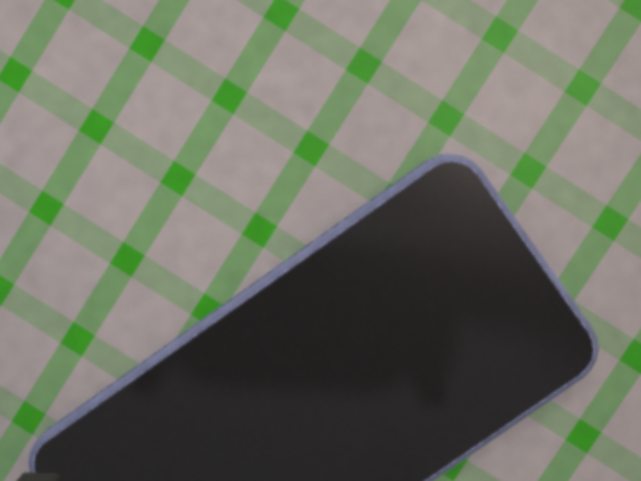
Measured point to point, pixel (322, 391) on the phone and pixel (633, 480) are 8.8cm apart.
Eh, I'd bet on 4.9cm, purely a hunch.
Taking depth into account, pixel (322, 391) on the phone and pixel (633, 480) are 8.8cm apart.
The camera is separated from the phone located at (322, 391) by 21.4cm.
